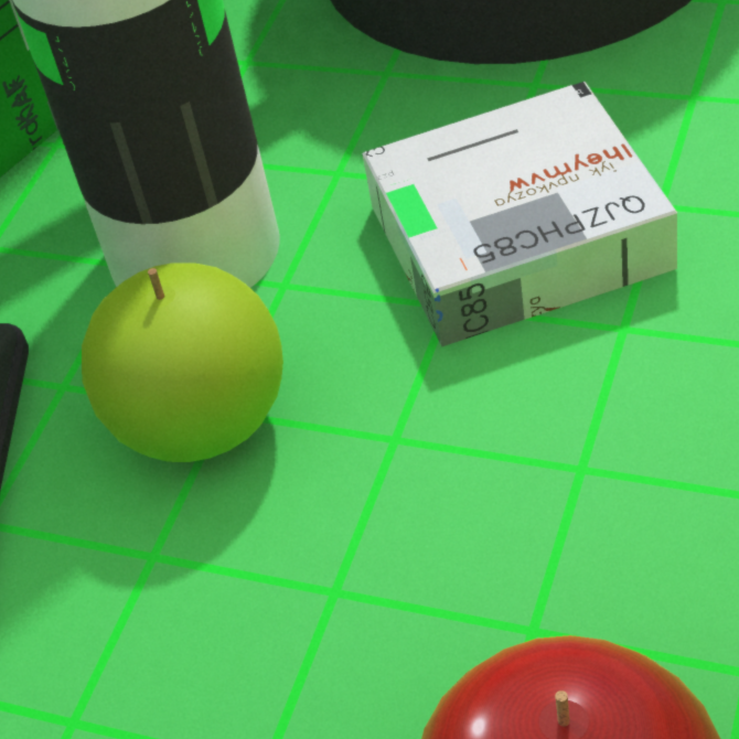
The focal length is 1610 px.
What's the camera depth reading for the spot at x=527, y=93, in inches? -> It's roughly 23.2 inches from the lens.
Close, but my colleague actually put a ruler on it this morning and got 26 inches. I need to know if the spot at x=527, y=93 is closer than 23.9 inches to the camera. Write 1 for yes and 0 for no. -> 0
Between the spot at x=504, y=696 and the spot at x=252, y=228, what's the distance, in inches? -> Straight line: 10 inches.
